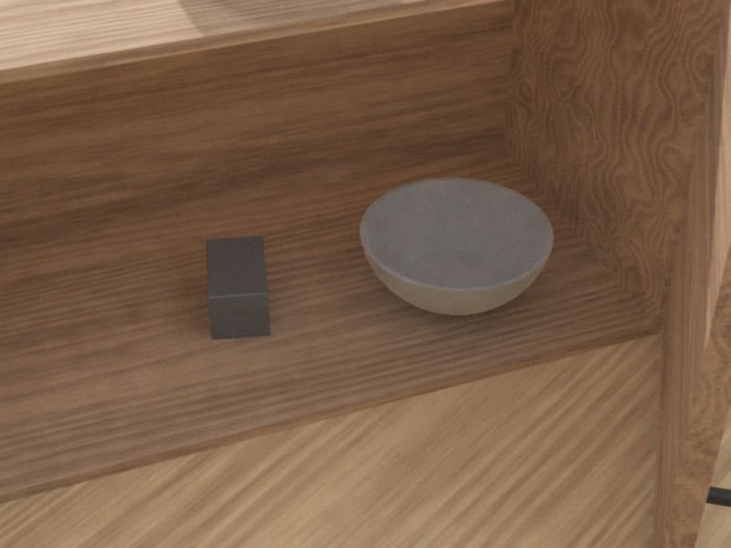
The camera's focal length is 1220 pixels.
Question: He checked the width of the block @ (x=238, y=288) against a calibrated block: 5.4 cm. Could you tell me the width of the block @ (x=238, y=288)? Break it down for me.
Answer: True size ≈ 5.4 cm (given)
No estimate is needed, so the answer is 5.4 cm.
